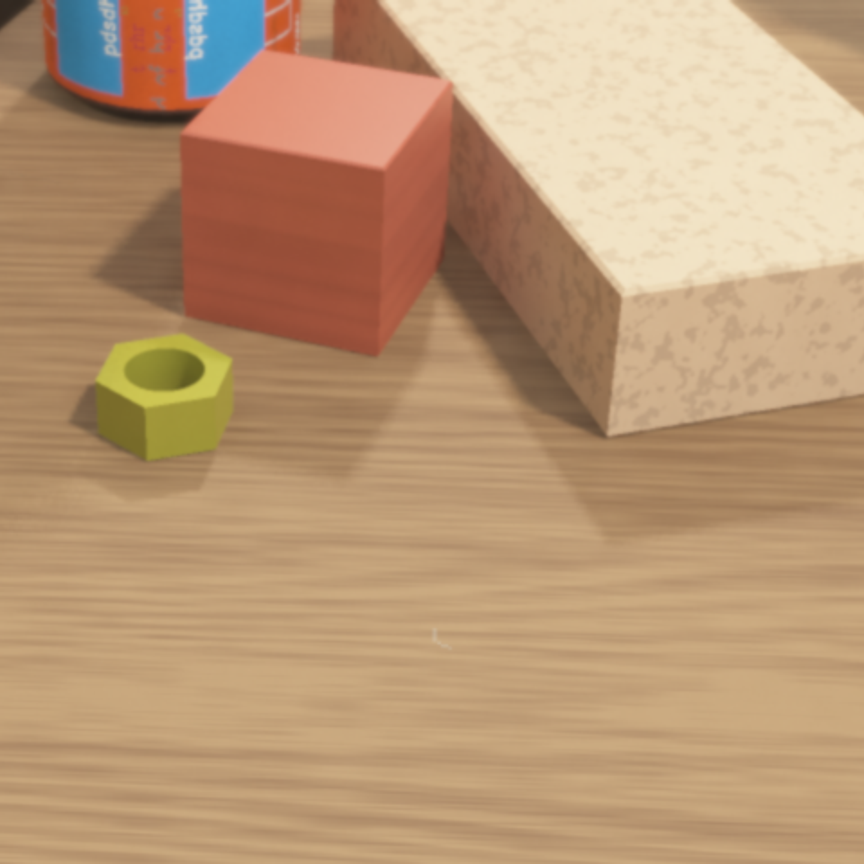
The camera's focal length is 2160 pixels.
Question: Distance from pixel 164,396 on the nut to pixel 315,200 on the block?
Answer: Just about 1.7 in.

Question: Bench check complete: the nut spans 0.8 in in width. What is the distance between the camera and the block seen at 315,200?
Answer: 13.4 in from the camera.

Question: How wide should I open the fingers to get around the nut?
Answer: 0.8 in, going by the figure you gave.

